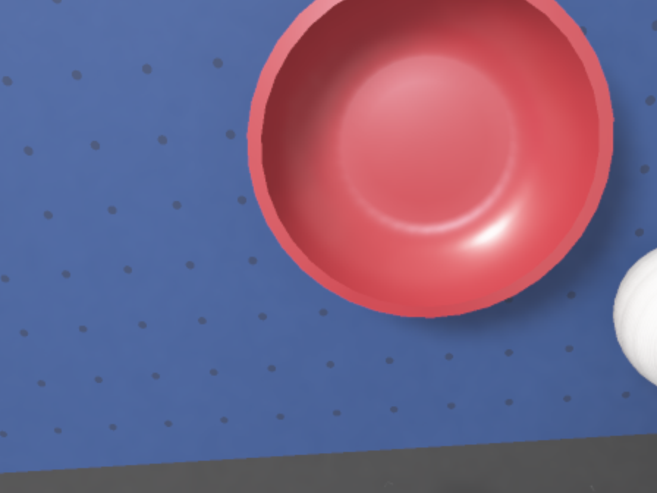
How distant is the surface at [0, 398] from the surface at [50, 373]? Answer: roughly 0.019 m
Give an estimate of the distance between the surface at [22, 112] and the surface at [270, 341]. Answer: roughly 0.086 m
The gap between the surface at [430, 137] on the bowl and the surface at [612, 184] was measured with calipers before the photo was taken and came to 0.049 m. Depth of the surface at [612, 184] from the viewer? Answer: roughly 0.141 m
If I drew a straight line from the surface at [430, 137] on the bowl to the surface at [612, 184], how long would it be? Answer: 0.049 m
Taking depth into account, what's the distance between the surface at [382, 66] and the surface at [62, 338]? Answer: roughly 0.118 m
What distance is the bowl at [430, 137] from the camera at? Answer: roughly 0.137 m
